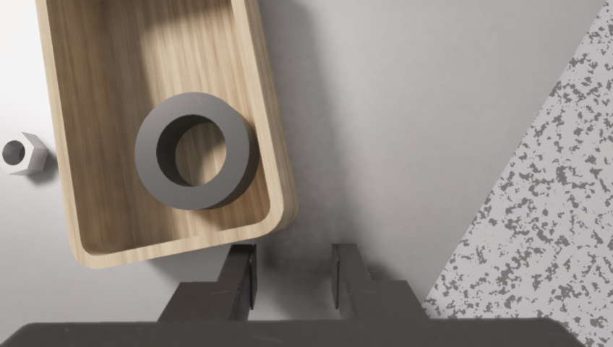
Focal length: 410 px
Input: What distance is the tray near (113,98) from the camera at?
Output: ~20.4 cm
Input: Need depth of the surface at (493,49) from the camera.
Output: ~18.7 cm
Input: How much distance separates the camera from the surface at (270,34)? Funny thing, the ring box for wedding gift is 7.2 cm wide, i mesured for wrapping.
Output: ~20 cm
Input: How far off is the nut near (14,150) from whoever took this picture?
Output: ~20.7 cm
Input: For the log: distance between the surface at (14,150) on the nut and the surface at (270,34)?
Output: ~14.4 cm
